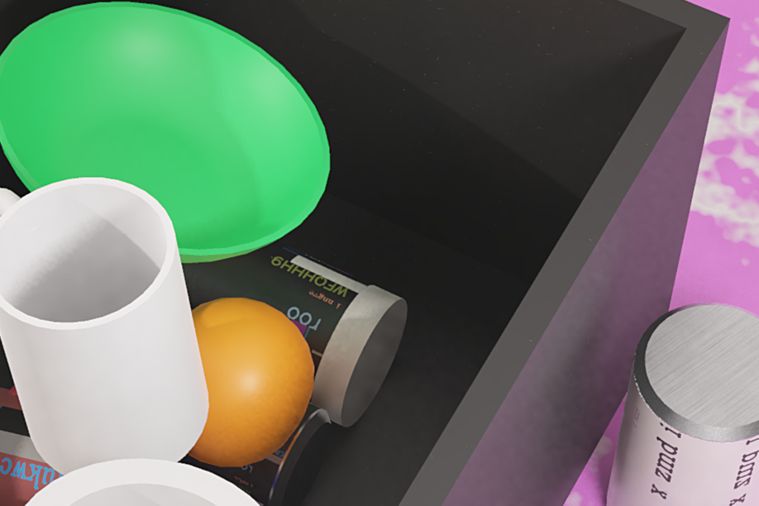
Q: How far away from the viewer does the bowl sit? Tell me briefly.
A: 110.6 cm from the camera.
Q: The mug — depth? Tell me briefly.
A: Roughly 93.4 cm.
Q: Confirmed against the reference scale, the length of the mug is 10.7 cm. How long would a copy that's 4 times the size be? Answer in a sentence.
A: Going by the figure you gave, it's 42.8 cm.
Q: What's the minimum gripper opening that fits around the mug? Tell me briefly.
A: 6.9 cm wide.
